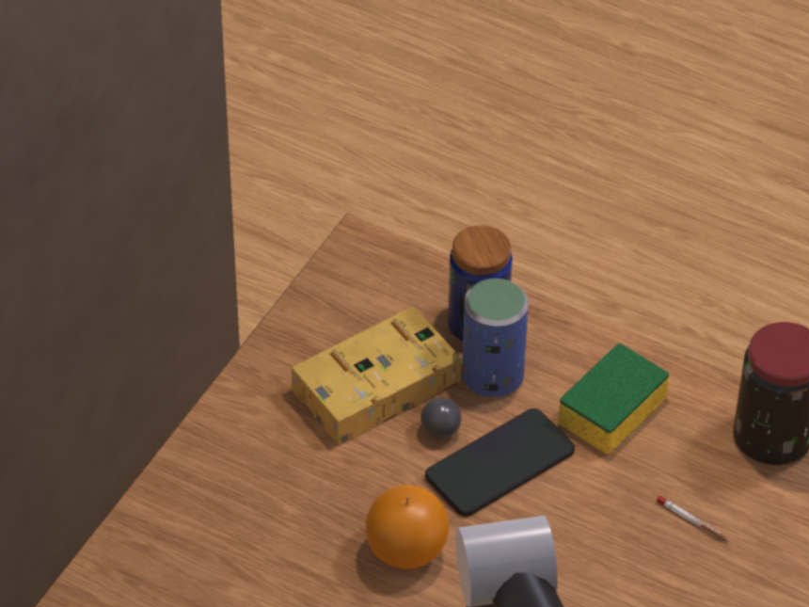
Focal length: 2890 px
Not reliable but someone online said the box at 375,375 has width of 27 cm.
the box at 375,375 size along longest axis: 16 cm.
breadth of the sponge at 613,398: 8 cm.
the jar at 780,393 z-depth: 291 cm.
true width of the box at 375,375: 10 cm.
